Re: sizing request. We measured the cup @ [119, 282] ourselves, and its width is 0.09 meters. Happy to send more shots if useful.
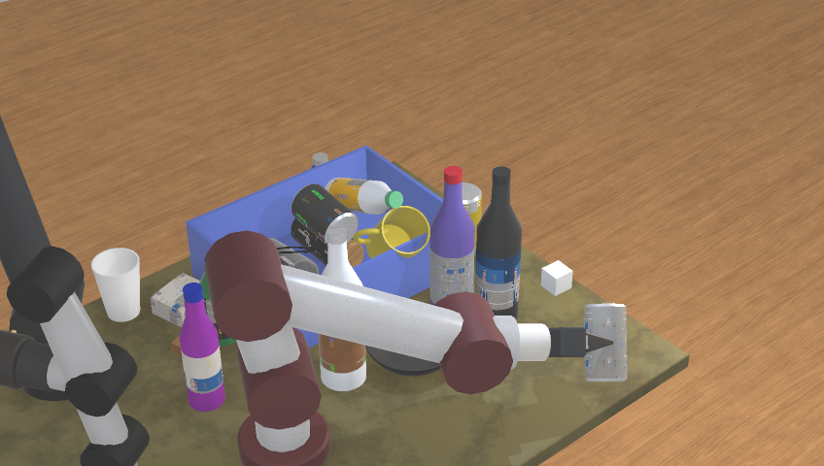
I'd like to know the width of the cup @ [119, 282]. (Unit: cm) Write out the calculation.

Physical size ≈ 9.0 cm, as given
No estimate is needed, so the answer is 9.0 cm.
